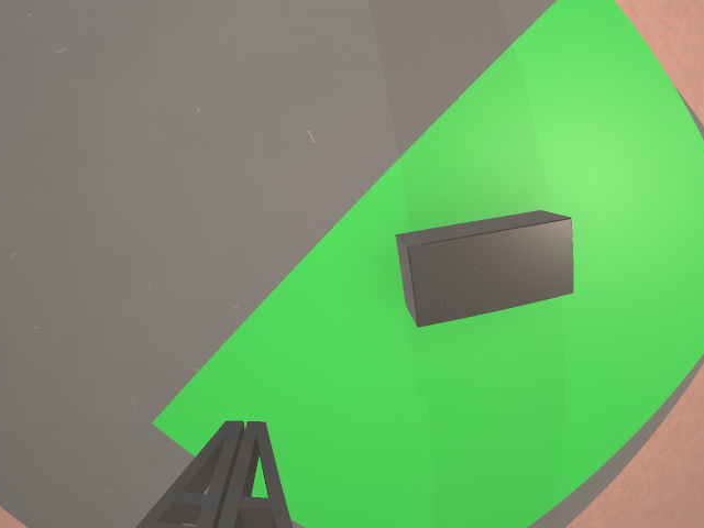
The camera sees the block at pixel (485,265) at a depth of 18.7 centimetres.
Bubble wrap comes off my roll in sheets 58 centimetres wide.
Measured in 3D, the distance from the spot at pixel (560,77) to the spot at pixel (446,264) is 13.7 centimetres.
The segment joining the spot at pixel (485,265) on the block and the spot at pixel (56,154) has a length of 25.3 centimetres.
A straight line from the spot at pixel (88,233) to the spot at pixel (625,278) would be 34.6 centimetres long.
